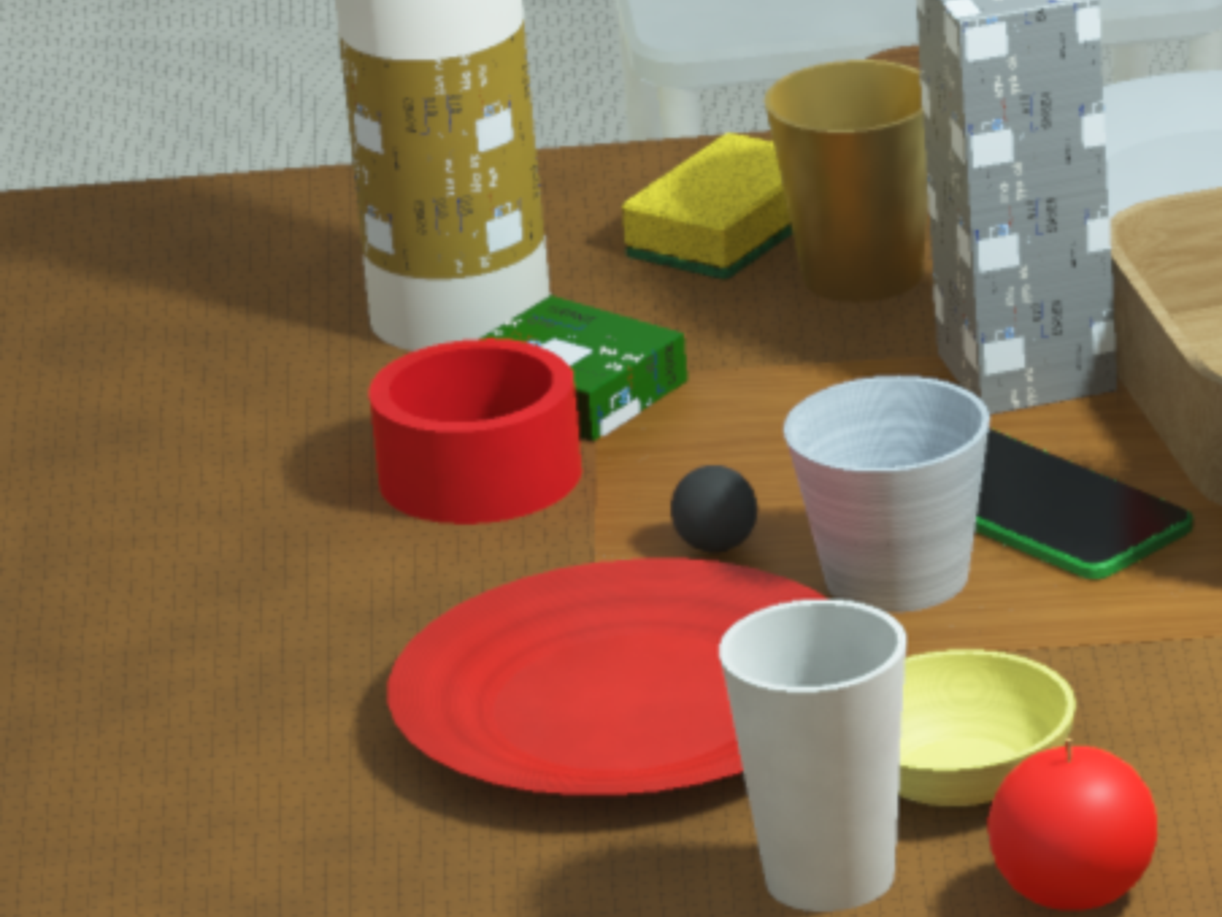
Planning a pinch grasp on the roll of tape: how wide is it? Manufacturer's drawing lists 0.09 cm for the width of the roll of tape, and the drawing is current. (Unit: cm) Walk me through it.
0.09 cm can't be right, so I'll go by the picture.
Depth ≈ 304.2 cm
Edges: (374, 442), (576, 420)
Size in pixels = √((576 - 374)² + (442 - 420)²) = 203 px
Focal length ≈ 6610 px
True size = depth · size in pixels / focal length = 304.2 · 203 / 6610 = 9.3 cm
